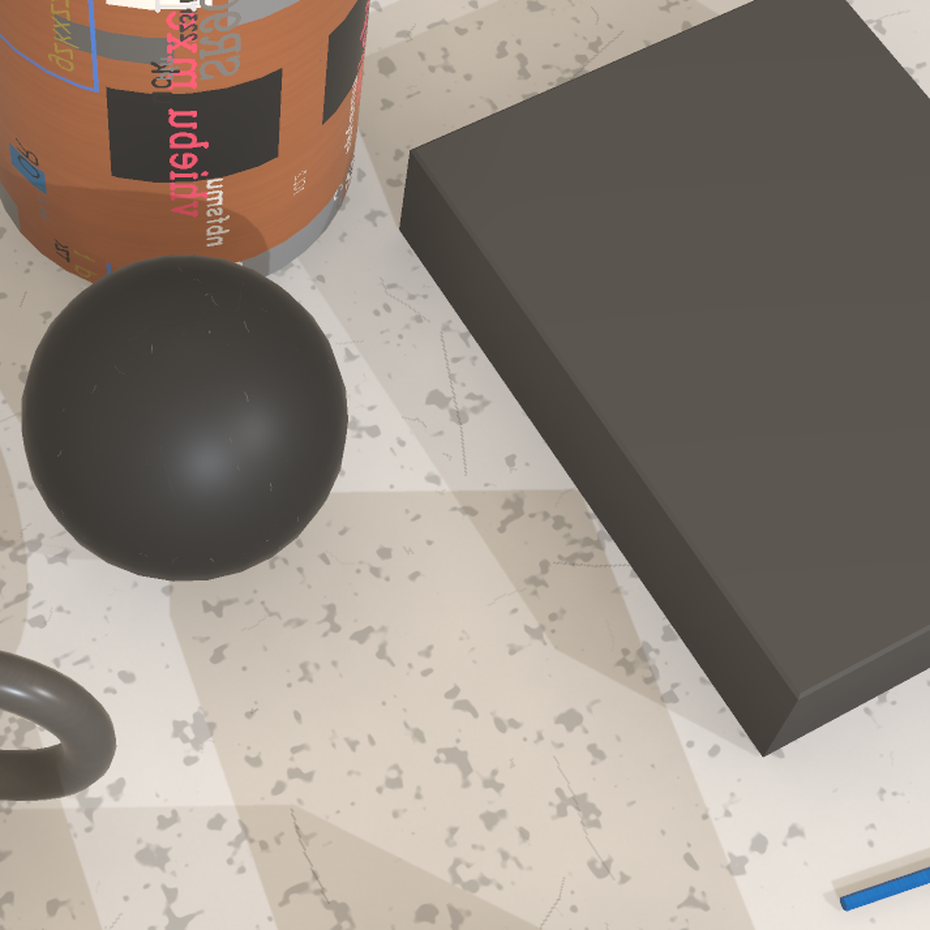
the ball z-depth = 42 cm
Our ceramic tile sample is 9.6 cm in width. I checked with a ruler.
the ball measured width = 6 cm
